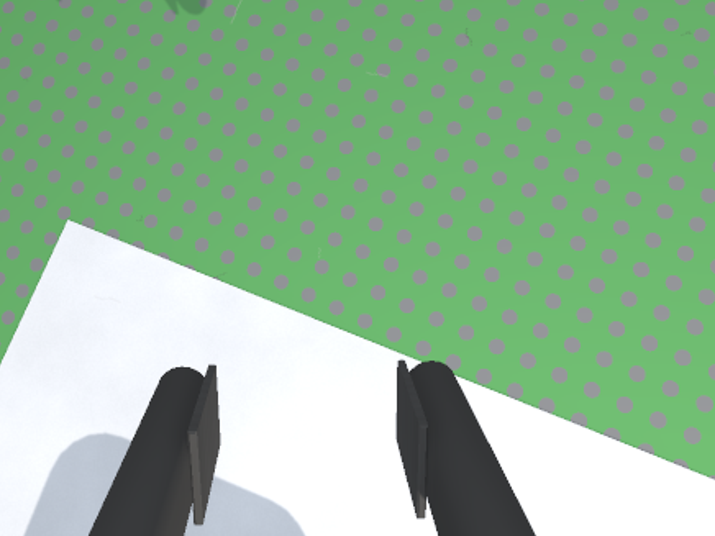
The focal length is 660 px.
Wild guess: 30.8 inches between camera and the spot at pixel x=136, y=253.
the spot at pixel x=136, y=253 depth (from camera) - 9.3 inches.
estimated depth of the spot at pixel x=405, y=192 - 9.2 inches.
